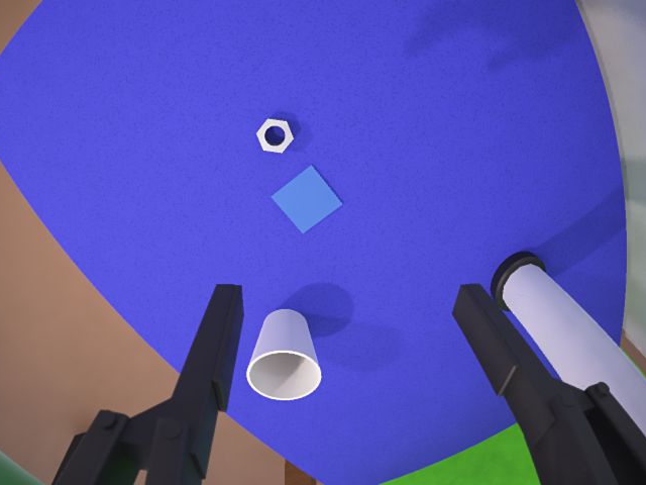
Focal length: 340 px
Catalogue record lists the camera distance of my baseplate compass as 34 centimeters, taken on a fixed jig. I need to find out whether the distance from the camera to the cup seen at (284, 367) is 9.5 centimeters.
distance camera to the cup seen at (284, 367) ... 41.6 centimeters
